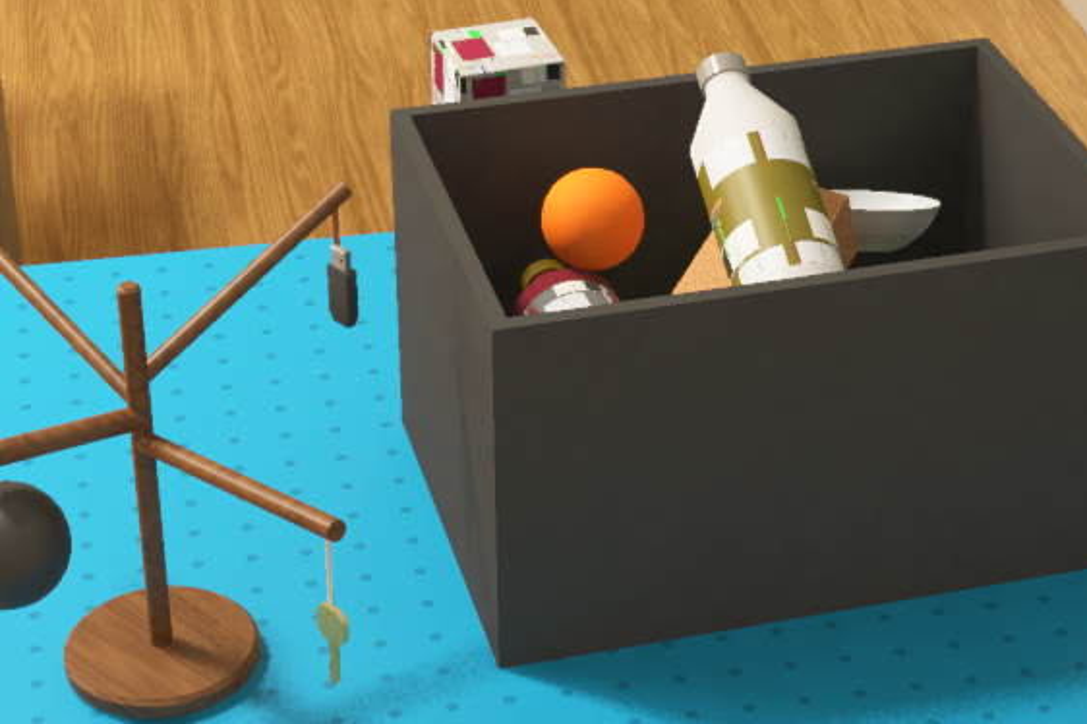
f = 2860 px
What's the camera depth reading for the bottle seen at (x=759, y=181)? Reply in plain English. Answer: I'd estimate 1.59 meters.
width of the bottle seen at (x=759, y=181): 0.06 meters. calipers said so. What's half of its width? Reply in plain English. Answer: That comes to 0.03 meters.
